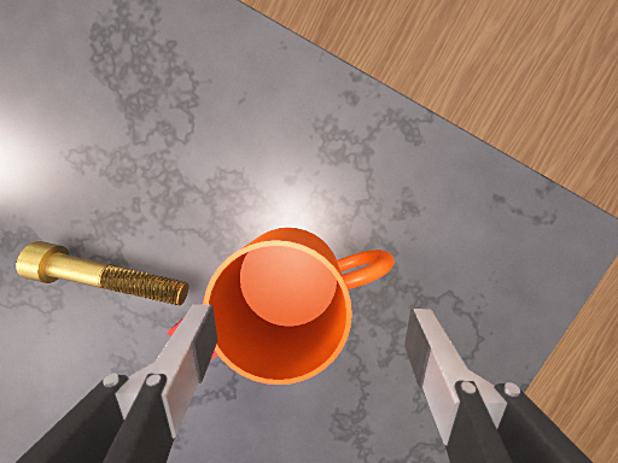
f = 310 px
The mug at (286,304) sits 263 millimetres from the camera.
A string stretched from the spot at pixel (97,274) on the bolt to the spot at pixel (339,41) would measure 969 millimetres.
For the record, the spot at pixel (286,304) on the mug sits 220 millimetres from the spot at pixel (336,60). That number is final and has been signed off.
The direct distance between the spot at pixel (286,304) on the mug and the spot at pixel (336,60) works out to 220 millimetres.
